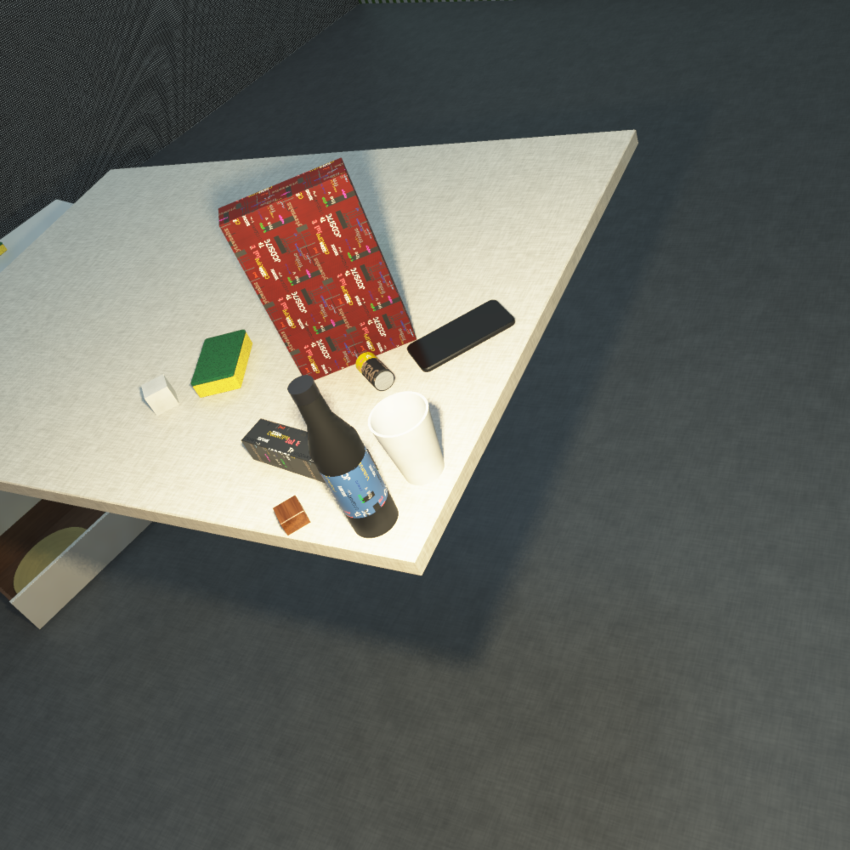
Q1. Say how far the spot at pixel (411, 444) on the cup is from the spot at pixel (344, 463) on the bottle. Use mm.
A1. 99

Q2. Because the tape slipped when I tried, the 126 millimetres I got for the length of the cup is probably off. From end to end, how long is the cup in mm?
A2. 116

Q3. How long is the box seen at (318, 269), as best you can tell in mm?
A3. 289

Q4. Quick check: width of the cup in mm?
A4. 66

